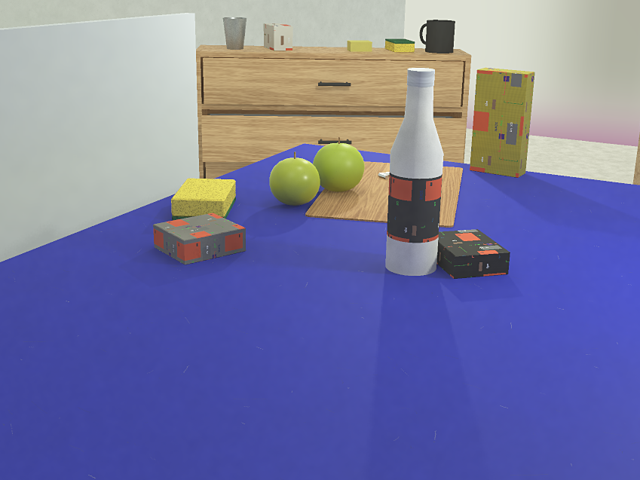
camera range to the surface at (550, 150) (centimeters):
529.2
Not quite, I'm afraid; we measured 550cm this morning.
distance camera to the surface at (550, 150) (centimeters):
550
